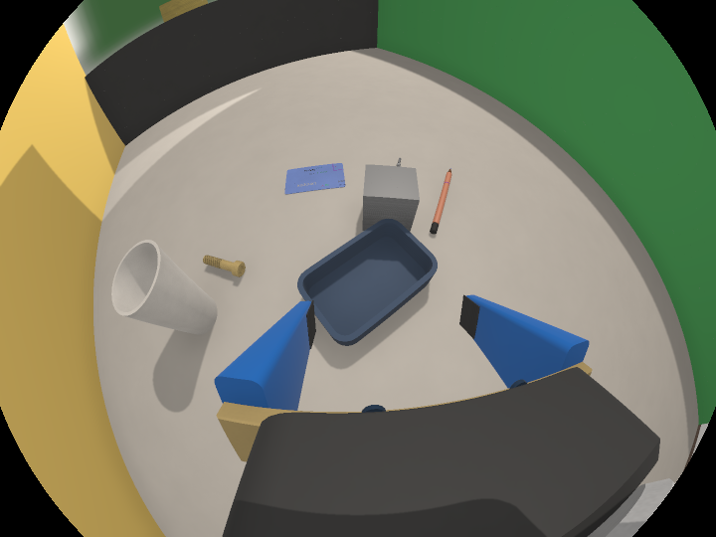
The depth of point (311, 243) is 276 mm.
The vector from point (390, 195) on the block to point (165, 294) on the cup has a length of 224 mm.
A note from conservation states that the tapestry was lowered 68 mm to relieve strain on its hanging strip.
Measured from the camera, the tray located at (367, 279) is 252 mm away.
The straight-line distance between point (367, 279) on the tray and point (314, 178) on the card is 174 mm.
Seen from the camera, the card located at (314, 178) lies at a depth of 324 mm.
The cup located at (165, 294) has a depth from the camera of 147 mm.
